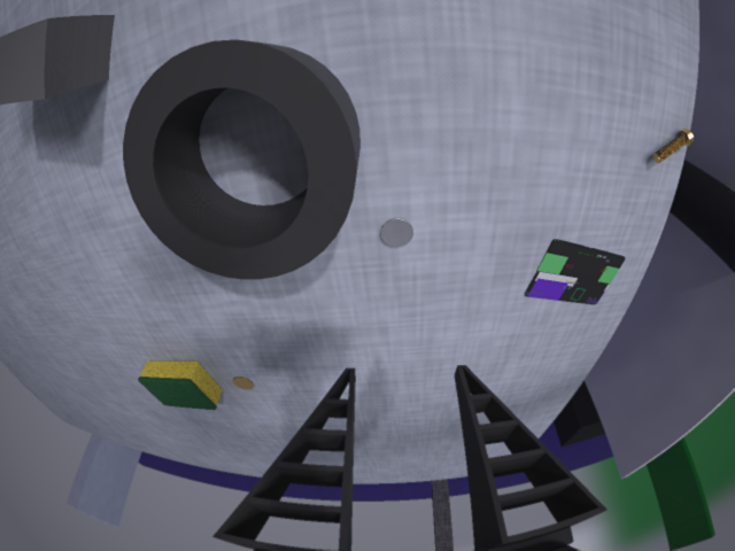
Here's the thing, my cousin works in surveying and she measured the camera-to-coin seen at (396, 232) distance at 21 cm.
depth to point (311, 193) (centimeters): 13.9
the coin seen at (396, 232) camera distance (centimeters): 21
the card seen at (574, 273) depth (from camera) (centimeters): 23
